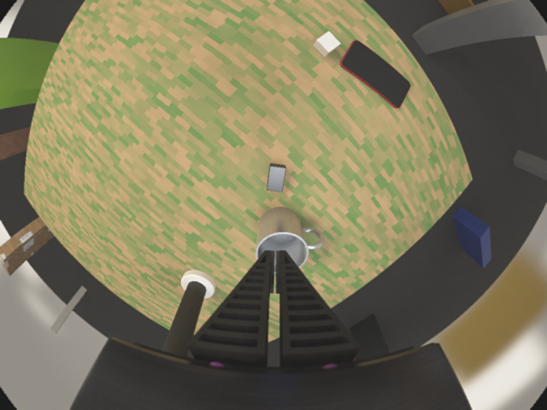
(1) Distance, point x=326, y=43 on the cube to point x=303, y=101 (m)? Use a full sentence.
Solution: The segment joining point x=326, y=43 on the cube and point x=303, y=101 has a length of 0.112 meters.
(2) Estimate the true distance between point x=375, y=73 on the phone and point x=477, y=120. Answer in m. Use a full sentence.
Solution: Measured in 3D, the distance from point x=375, y=73 on the phone to point x=477, y=120 is 1.793 meters.
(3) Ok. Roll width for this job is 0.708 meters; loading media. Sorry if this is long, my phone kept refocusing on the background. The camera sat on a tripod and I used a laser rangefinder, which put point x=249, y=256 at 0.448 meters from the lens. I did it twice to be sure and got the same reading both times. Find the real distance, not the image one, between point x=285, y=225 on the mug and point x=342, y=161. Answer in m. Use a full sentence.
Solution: Measured point to point, point x=285, y=225 on the mug and point x=342, y=161 are 0.162 meters apart.
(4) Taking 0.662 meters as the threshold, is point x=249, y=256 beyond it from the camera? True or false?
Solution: false
